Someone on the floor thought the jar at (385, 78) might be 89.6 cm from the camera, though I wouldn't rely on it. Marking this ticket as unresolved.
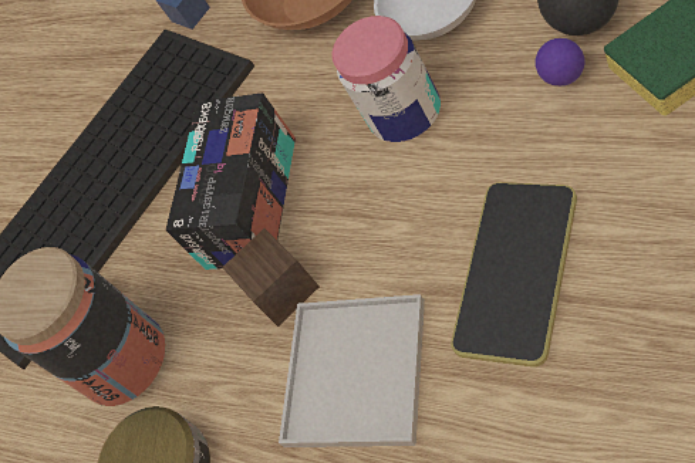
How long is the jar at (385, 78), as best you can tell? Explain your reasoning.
Distance from the camera ≈ 86.2 cm
Edge pixels: (356, 21), (414, 137)
Size in the image = √((414 - 356)² + (137 - 21)²) = 130 px
Focal length ≈ 1030 px
Real size = distance from the camera · size in the image / focal length = 86.2 · 130 / 1030 = 10.9 cm
